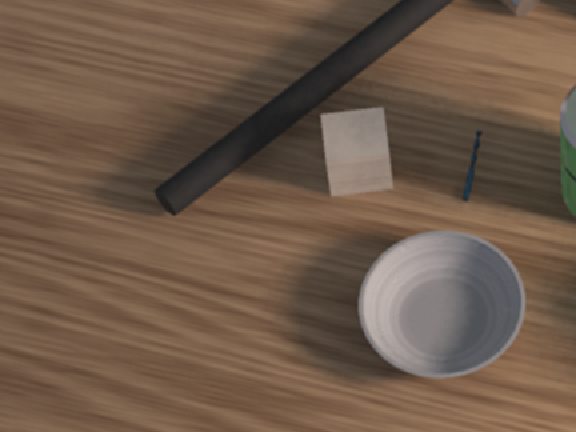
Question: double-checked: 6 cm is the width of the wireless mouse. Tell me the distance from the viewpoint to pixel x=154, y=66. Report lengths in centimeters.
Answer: 249 cm

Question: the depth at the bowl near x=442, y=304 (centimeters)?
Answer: 236 cm

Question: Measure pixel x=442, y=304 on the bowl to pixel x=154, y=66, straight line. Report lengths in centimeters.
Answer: 31 cm

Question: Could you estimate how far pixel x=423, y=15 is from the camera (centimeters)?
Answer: 246 cm

